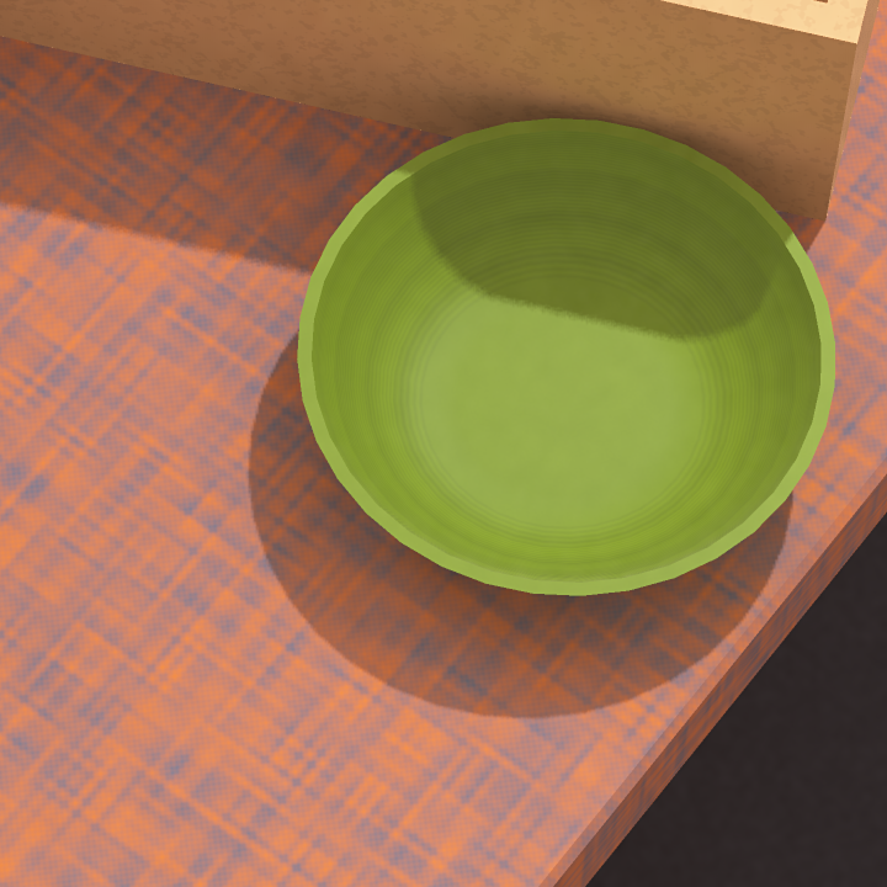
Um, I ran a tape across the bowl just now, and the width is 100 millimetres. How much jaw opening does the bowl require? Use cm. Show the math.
Actual span ≈ 10.0 cm (as stated)
So the width is 10.0 cm.
